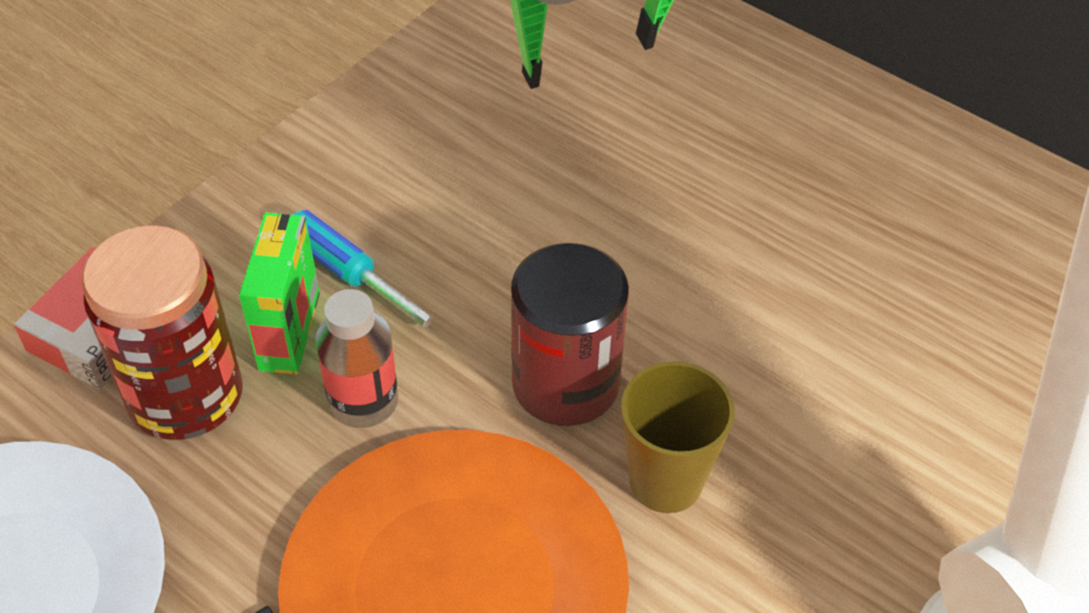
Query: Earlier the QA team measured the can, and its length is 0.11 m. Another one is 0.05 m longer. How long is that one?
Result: That comes to 0.16 m.
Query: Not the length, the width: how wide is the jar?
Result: 0.067 m wide.
